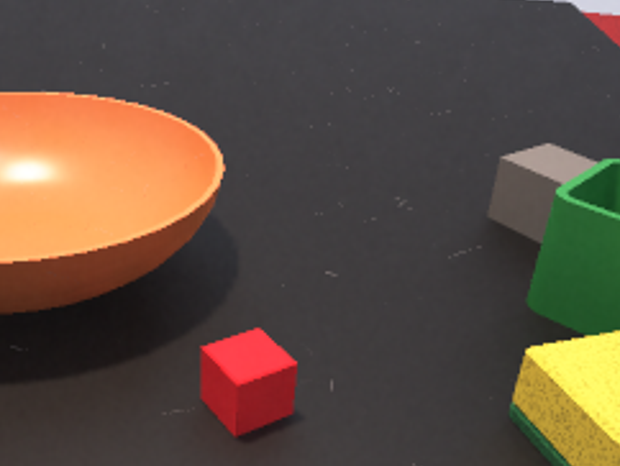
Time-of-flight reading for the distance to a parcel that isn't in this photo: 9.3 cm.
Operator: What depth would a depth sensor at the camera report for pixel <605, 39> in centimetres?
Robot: 86.4
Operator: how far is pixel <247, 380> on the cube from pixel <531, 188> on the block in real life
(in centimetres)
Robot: 22
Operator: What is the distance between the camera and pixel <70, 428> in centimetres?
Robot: 26.1
